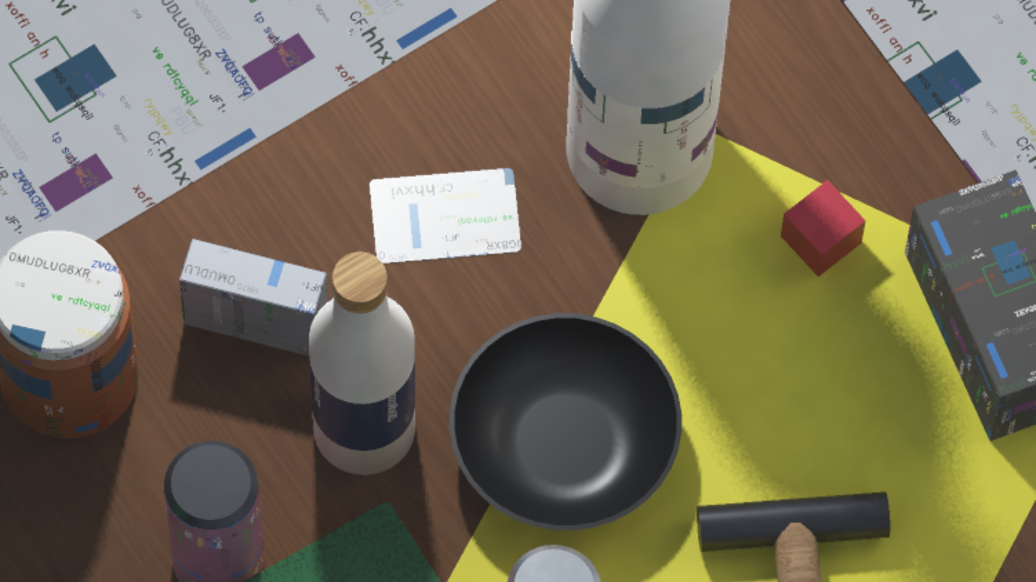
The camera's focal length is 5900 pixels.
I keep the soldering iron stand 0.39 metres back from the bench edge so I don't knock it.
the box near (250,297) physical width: 0.08 metres
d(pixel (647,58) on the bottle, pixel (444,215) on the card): 0.25 metres
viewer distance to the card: 3.51 metres
